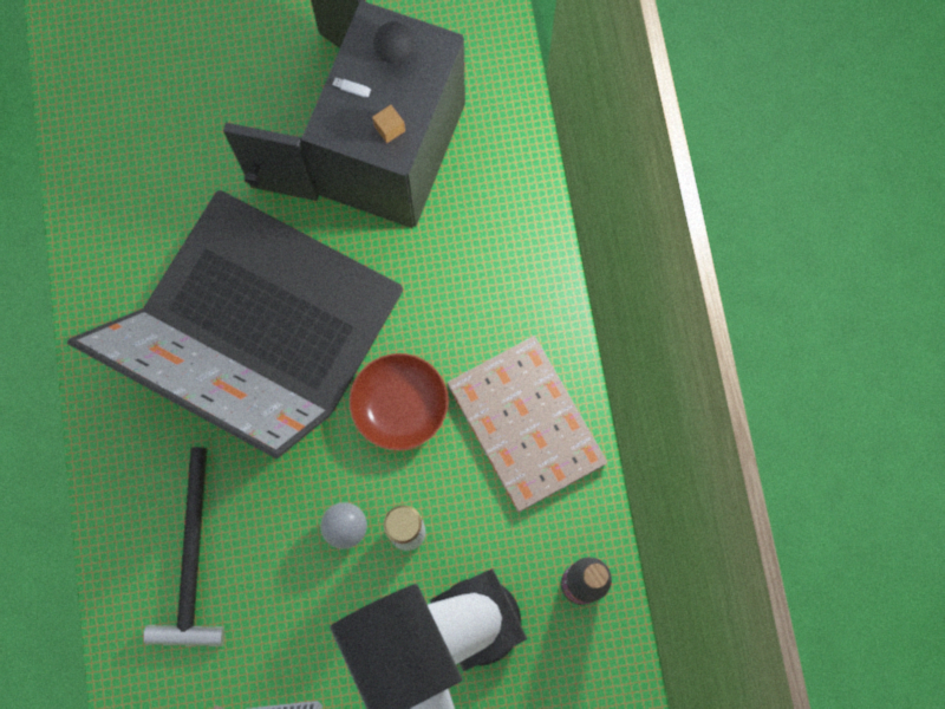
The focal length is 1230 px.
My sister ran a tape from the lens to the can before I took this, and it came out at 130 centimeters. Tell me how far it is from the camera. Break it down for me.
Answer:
Depth = 130.0 cm (from the question)
So the depth is 130.0 cm.
